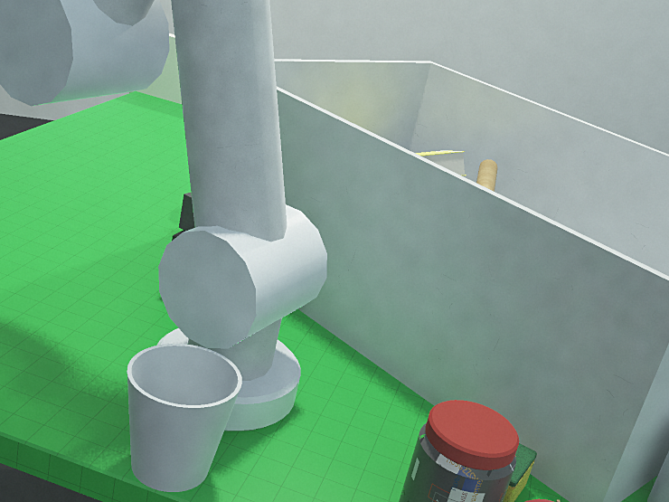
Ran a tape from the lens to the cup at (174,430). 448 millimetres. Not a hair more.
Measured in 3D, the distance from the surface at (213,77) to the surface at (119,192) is 383 millimetres.
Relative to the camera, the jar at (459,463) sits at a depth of 451 millimetres.
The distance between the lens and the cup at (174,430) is 448 millimetres.
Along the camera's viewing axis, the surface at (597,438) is 519 millimetres out.
